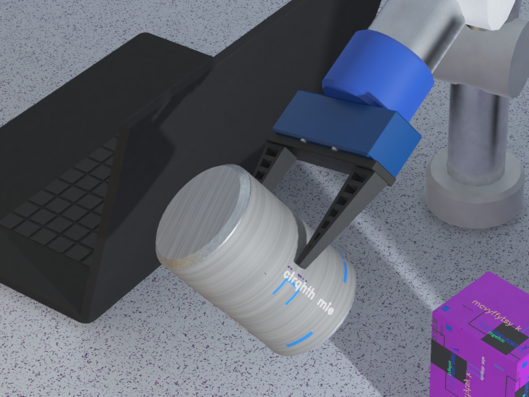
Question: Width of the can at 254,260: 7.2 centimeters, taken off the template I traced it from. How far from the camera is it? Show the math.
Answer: True size ≈ 7.2 cm (as stated)
Endpoints: (219, 308), (295, 213)
Size in pixels = √((295 - 219)² + (308 - 213)²) = 122 px
Focal length ≈ 1510 px
Depth = focal length × true size / size in pixels = 1510 × 7.2 / 122 = 89.1 cm
